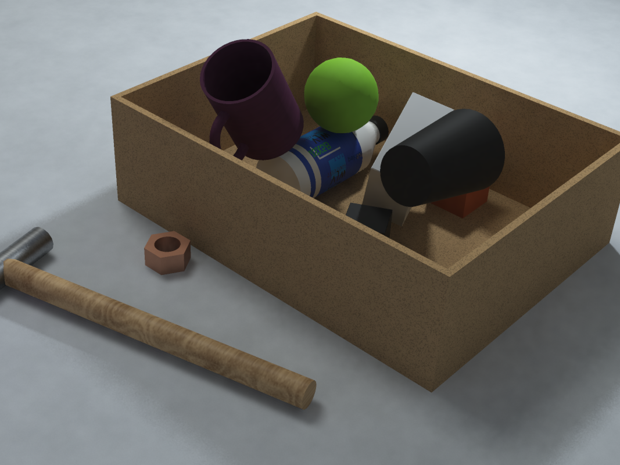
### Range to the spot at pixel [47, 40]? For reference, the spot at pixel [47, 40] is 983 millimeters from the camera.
983 millimeters

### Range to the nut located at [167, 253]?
688 millimeters

